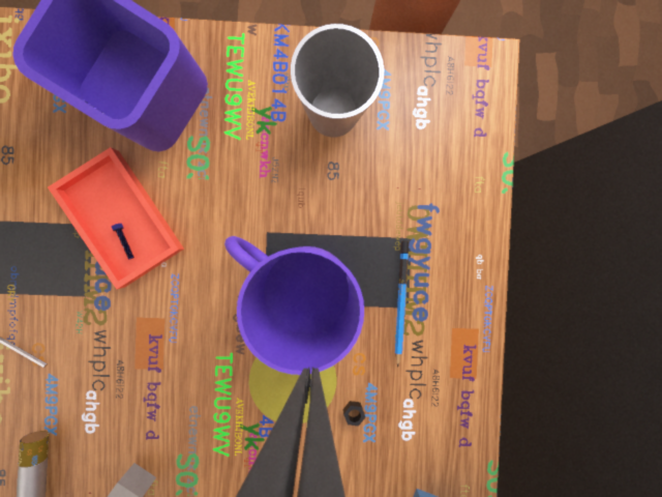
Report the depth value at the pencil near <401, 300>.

31.9 centimetres

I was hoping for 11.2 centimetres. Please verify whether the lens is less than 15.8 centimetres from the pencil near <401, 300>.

nope

